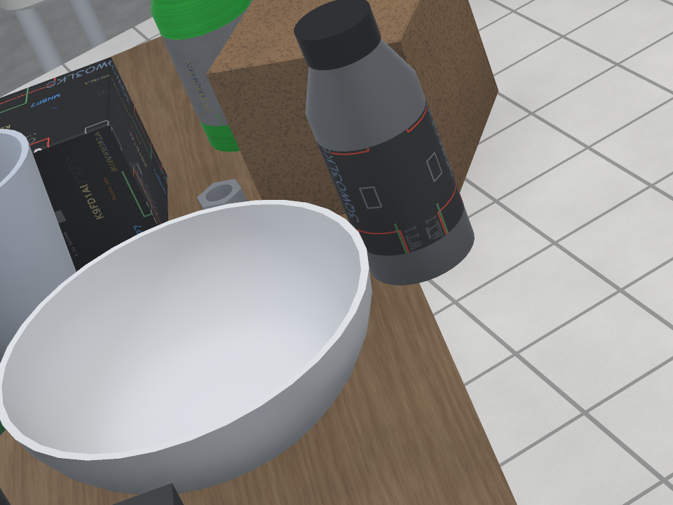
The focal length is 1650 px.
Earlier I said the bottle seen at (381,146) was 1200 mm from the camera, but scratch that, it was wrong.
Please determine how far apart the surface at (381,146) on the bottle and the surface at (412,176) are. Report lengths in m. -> 0.019 m
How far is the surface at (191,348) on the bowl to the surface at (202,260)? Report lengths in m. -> 0.035 m
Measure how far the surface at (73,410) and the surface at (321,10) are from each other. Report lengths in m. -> 0.178 m
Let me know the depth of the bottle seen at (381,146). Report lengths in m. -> 0.617 m
